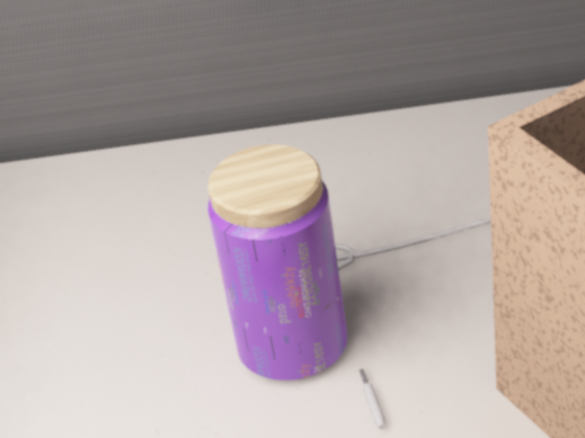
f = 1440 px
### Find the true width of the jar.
7.8 centimeters

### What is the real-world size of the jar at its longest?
16.5 centimeters

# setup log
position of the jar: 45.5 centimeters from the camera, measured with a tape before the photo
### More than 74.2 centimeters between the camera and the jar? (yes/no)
no

